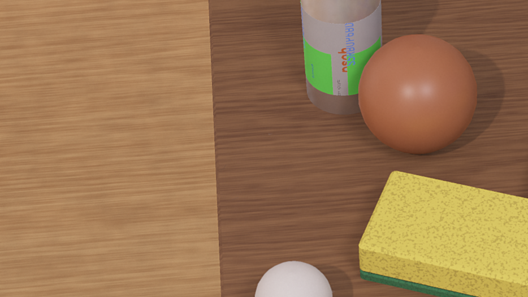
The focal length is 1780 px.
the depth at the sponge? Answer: Maybe 36.5 inches.
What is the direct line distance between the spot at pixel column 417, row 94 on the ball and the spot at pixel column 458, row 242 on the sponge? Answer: About 3.6 inches.
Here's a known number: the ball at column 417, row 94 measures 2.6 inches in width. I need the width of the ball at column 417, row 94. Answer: I'll go with the given 2.6 inches.
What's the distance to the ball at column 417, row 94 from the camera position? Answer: It's 38.5 inches away.
